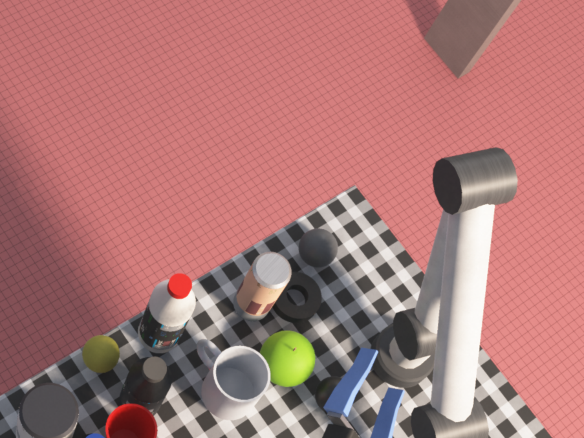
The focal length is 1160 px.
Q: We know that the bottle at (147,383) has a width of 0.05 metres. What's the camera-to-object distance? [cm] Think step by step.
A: True span ≈ 5.0 cm (your figure)
Edges: (127, 376), (167, 392)
Span in pixels = √((167 - 127)² + (392 - 376)²) = 43 px
Depth = focal length × true span / span in pixels = 1160 × 5.0 / 43 = 134.9 cm
